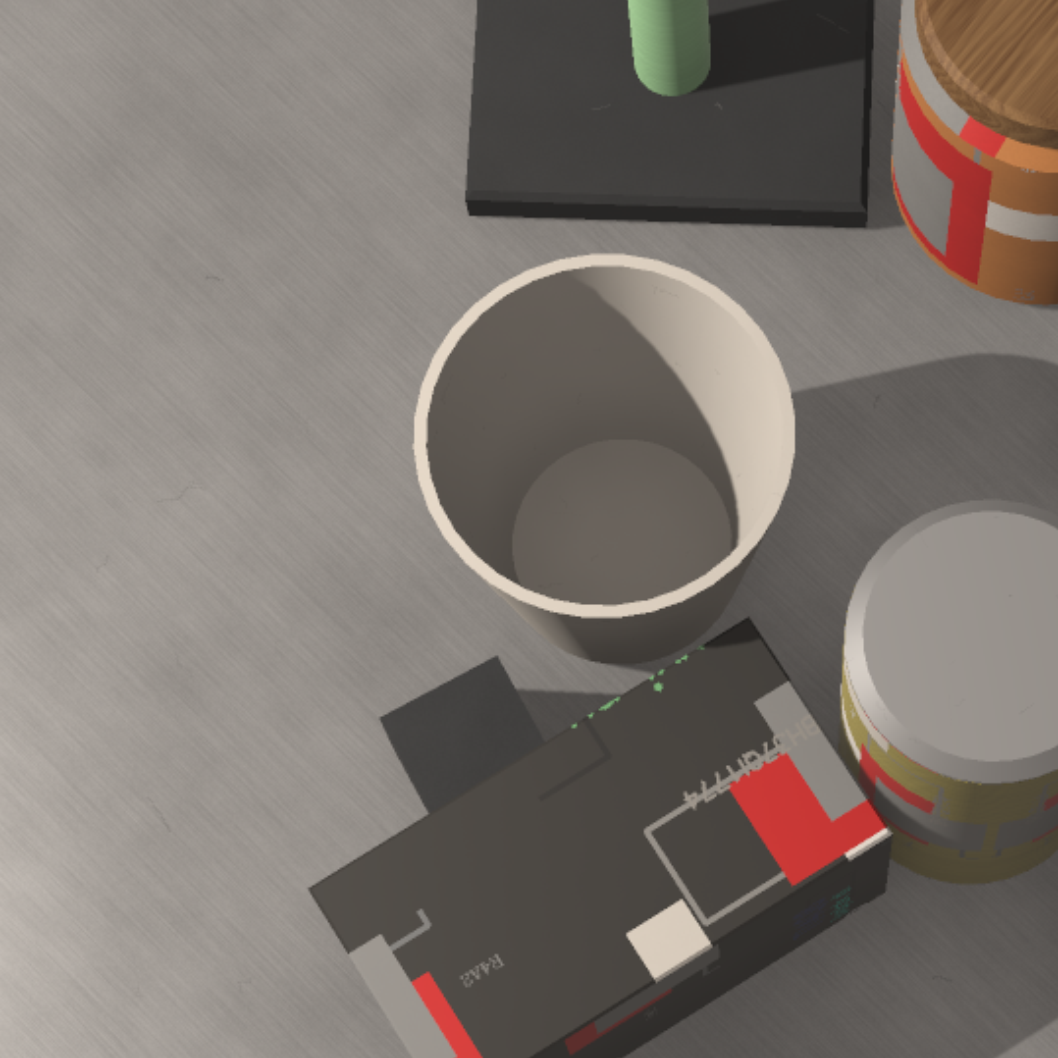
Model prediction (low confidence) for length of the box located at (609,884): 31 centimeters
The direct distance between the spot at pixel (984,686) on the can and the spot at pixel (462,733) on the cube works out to 15 centimeters.
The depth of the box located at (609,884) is 85 centimeters.
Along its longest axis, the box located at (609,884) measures 12 centimeters.
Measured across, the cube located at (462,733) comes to 3 centimeters.
